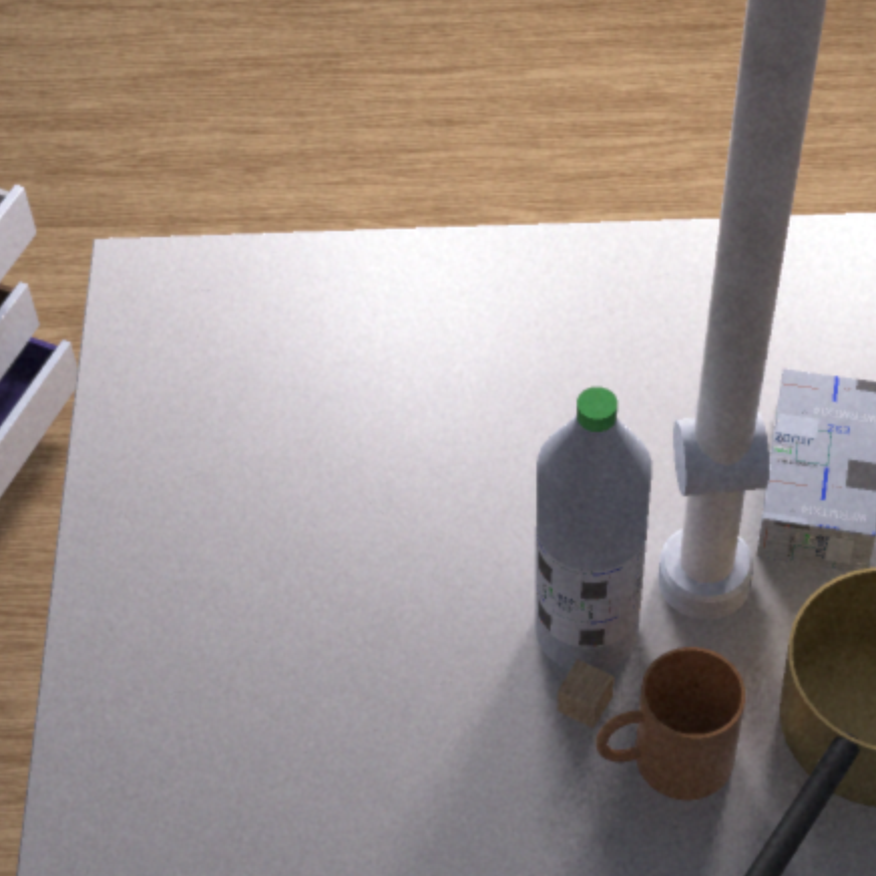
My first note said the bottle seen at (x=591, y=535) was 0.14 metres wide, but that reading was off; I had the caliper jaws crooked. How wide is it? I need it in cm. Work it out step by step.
Depth ≈ 154.0 cm
Edge pixels: (536, 527), (644, 529)
Size in the image = √((644 − 536)² + (529 − 527)²) = 108 px
Focal length ≈ 2010 px
True size = depth × size in the image ÷ focal length = 154.0 × 108 ÷ 2010 = 8.3 cm
